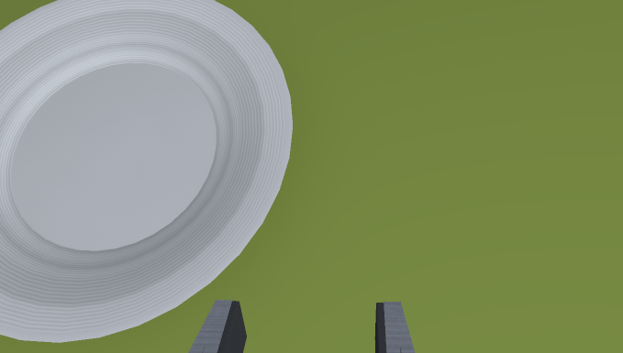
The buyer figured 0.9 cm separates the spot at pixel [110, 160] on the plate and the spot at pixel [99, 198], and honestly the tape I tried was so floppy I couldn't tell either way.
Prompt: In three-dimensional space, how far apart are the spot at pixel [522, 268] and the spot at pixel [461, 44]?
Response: 10.2 cm

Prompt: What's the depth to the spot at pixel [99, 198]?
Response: 19.1 cm

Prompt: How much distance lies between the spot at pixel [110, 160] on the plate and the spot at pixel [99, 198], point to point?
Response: 1.7 cm

